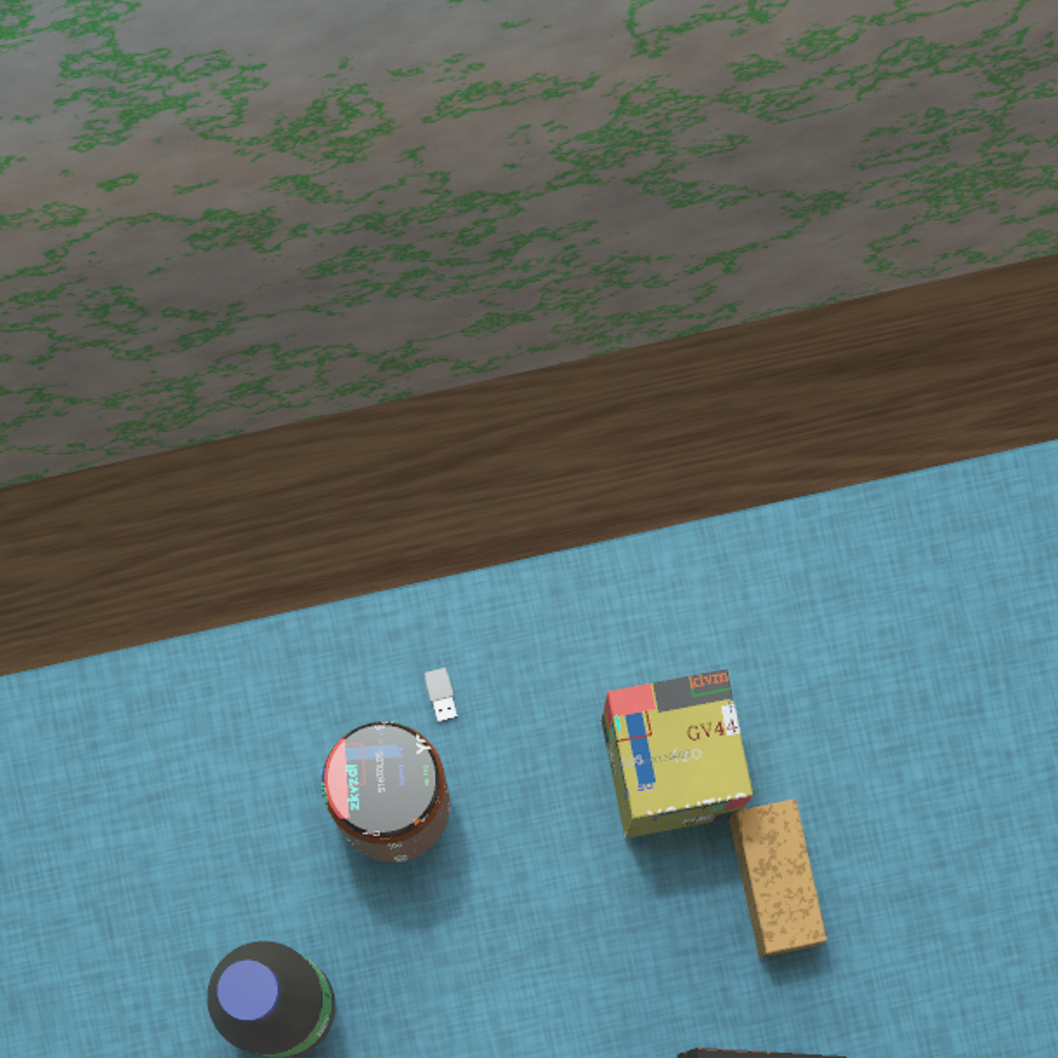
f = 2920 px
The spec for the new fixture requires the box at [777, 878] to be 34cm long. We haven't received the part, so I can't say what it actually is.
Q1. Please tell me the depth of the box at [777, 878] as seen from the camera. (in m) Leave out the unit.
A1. 1.65

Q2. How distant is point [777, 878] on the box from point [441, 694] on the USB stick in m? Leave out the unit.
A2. 0.23

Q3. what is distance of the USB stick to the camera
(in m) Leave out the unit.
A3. 1.7

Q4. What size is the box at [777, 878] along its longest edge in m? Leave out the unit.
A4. 0.08

